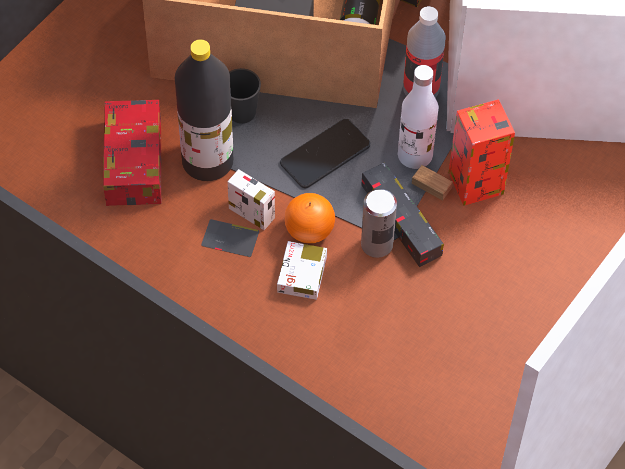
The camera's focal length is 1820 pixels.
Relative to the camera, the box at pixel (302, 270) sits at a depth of 2.95 m.
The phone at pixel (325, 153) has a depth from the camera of 3.09 m.
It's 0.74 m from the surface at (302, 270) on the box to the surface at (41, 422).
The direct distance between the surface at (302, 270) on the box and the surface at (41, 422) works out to 0.74 m.
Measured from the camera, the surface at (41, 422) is 3.23 m away.
